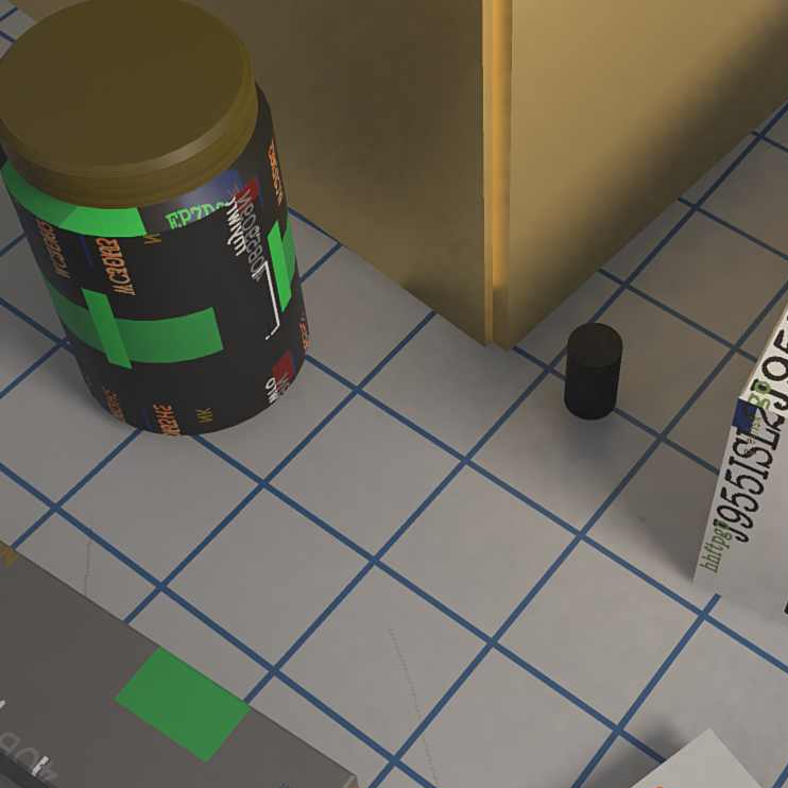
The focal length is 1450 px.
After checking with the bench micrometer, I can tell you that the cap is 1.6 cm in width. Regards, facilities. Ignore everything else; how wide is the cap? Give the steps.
Actual span: about 1.6 cm, as given
Answer: 1.6 cm
